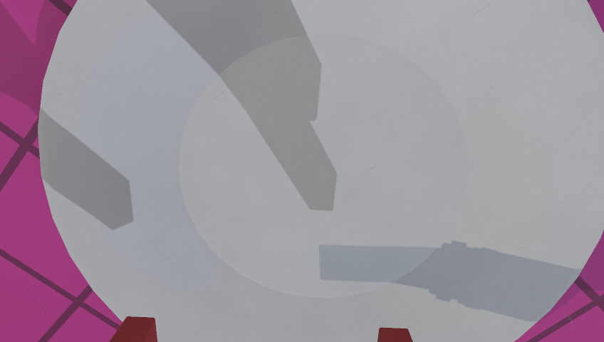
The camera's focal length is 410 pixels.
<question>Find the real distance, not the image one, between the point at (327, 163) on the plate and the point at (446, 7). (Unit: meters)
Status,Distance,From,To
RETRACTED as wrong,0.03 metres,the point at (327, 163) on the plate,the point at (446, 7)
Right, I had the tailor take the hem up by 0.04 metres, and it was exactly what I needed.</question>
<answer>~0.06 metres</answer>
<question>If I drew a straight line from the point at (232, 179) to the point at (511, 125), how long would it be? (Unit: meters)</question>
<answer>~0.1 metres</answer>
